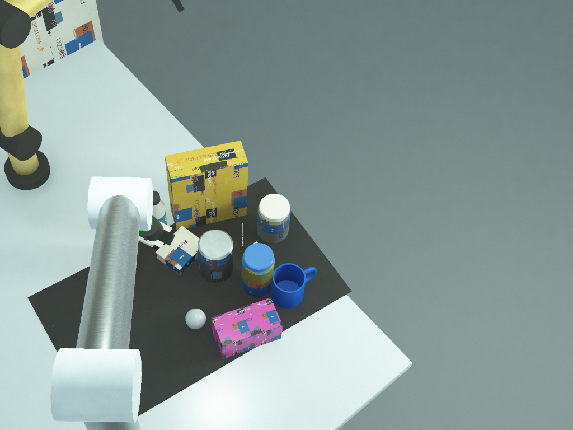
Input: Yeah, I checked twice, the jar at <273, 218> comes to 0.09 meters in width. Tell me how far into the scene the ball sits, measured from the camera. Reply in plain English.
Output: The camera is 2.19 meters from the ball.
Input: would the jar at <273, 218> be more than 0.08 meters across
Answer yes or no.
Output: Yes.
